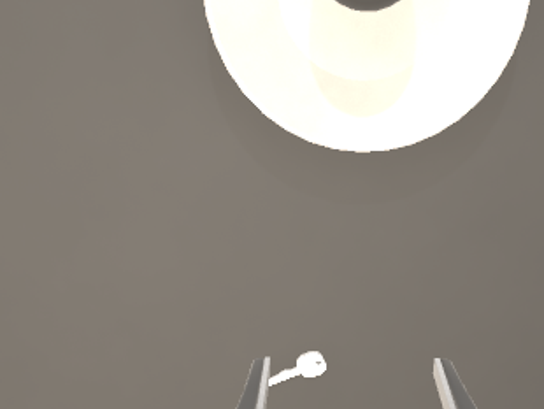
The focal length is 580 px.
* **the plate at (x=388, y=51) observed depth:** 334 mm
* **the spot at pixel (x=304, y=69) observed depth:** 338 mm
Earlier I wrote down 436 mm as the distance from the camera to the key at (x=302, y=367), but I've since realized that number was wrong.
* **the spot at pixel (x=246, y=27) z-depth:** 326 mm
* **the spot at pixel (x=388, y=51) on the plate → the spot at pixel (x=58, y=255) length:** 243 mm
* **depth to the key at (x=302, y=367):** 408 mm
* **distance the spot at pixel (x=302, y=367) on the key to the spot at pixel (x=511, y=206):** 182 mm
